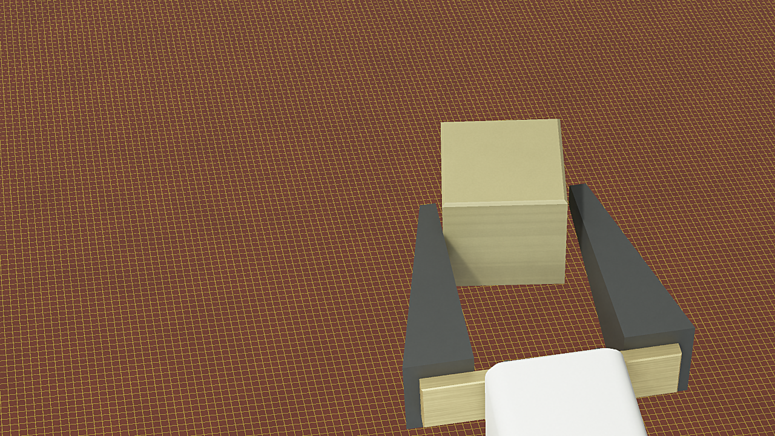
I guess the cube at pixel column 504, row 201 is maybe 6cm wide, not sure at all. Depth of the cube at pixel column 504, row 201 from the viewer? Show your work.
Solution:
Physical size ≈ 5.0 cm
Edge pixels: (442, 204), (566, 201)
Size in pixels = √((566 − 442)² + (204 − 201)²) = 124 px
Focal length ≈ 1660 px
Distance from the camera = focal length × physical size ÷ size in pixels = 1660 × 5.0 ÷ 124 = 66.9 cm
